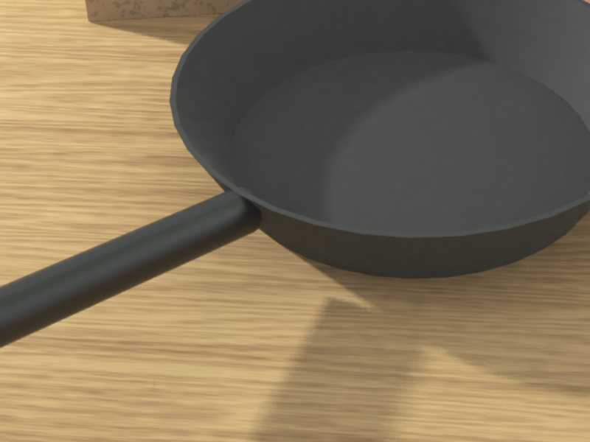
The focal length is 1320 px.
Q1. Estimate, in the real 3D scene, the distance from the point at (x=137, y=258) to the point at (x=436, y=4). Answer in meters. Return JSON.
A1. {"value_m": 0.281}

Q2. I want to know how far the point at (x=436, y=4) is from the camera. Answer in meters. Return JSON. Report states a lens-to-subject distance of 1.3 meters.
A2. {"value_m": 1.3}

